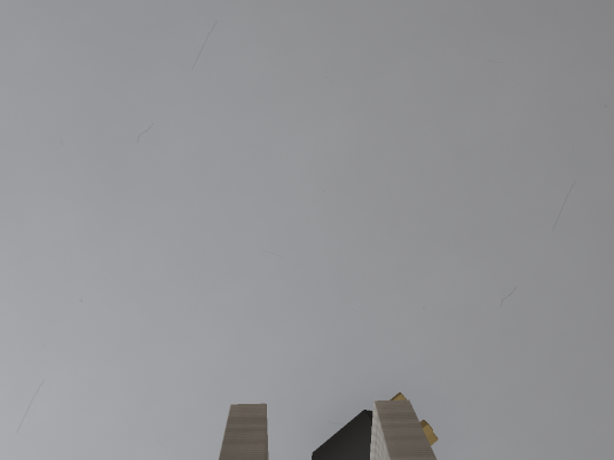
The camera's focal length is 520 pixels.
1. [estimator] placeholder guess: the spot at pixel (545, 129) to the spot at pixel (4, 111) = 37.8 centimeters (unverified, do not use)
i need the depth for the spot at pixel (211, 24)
Approx. 27.8 centimeters.
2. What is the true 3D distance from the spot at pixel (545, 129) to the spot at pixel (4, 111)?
Approx. 28.5 centimeters.
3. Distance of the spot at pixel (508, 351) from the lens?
Approx. 26.8 centimeters.
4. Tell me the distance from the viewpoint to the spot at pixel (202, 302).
Approx. 26.4 centimeters.
